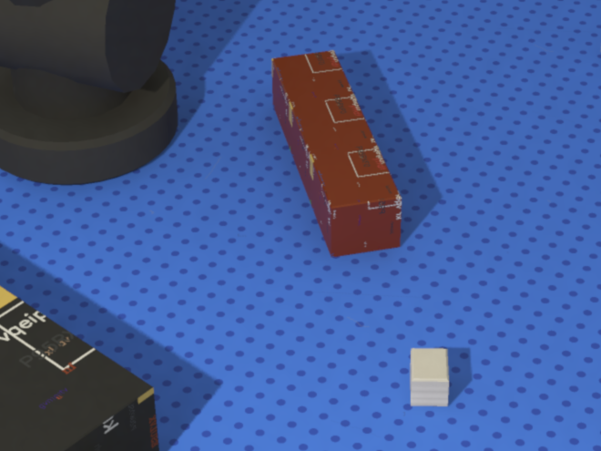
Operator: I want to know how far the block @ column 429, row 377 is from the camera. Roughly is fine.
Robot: 93 centimeters
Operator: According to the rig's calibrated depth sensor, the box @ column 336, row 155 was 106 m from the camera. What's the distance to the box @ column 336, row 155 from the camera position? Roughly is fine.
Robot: 106 m can't be right. It looks like about 106 centimeters.
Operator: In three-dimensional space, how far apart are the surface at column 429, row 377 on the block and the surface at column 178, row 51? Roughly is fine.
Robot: 41 centimeters
